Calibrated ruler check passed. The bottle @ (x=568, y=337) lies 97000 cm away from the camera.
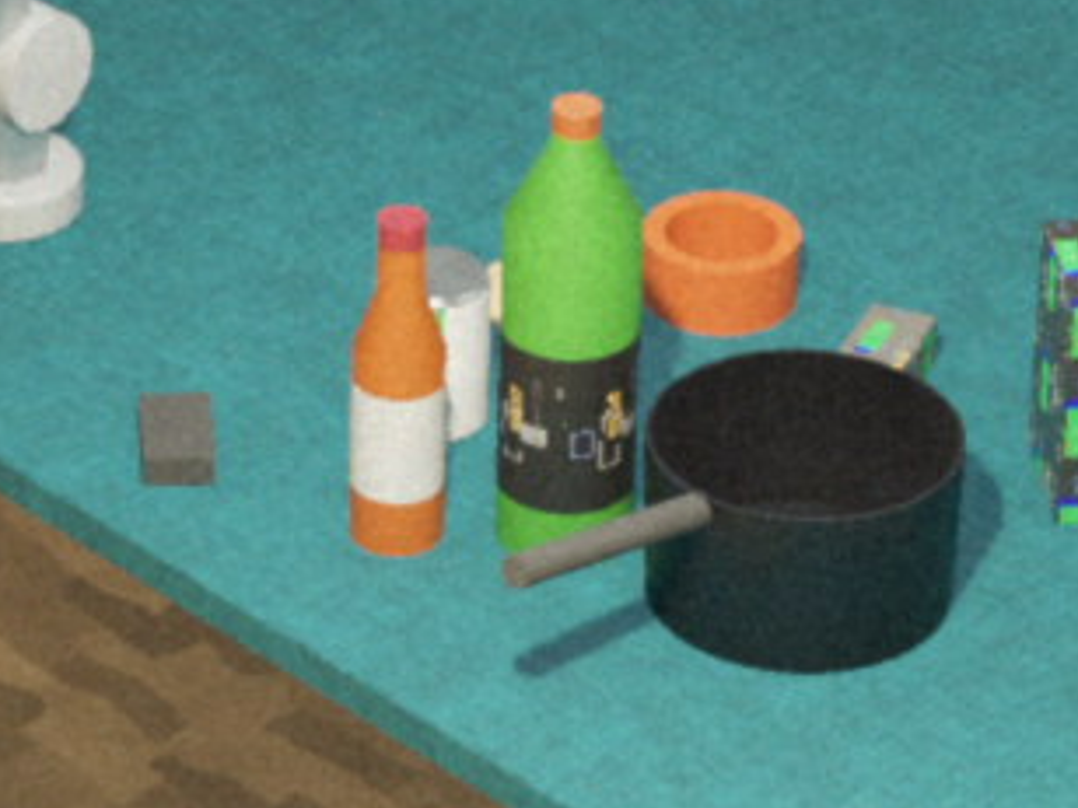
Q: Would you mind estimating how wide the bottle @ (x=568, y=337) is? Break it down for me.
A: 97000 cm can't be right, so I'll go by the picture.
Distance ≈ 500.6 cm
Opposite edges: (502, 322), (639, 325)
Apparent span = √((639 - 502)² + (325 - 322)²) = 137 px
Focal length ≈ 8070 px
True span = distance × apparent span / focal length = 500.6 × 137 / 8070 = 8.5 cm
